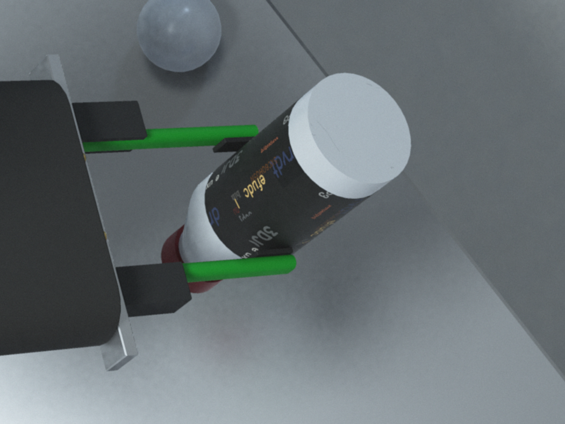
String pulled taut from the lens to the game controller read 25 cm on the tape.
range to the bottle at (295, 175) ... 96 cm
